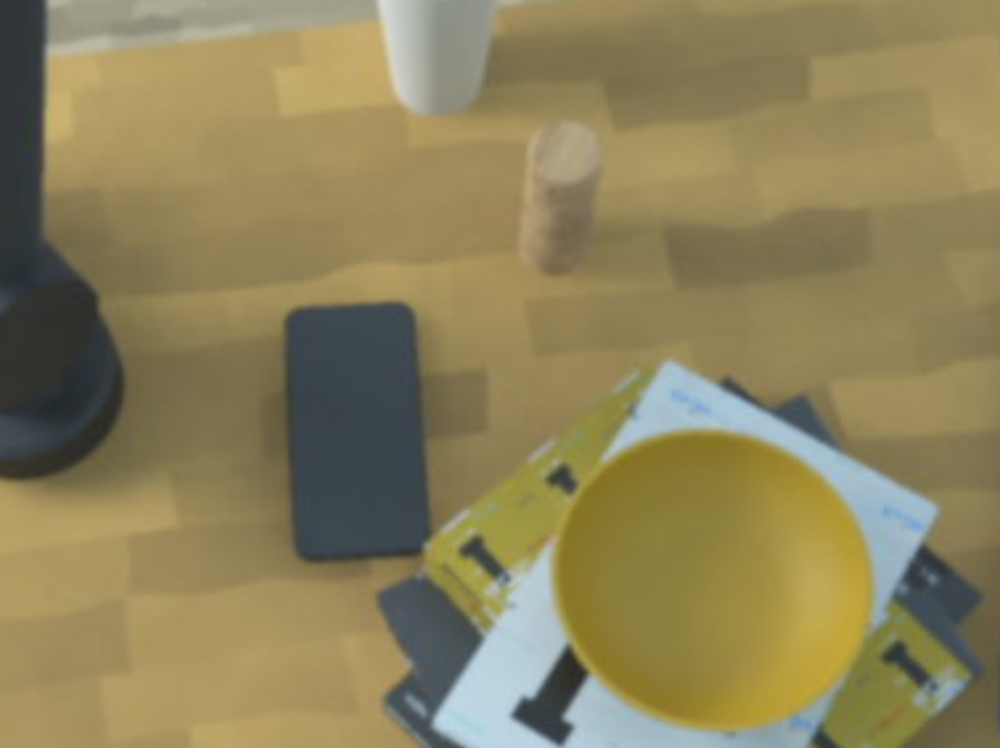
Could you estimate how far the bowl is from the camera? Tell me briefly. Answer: 74.1 centimetres.
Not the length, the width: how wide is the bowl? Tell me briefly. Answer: Maybe 13.6 centimetres.
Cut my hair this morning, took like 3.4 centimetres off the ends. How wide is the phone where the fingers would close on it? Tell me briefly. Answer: 6.7 centimetres
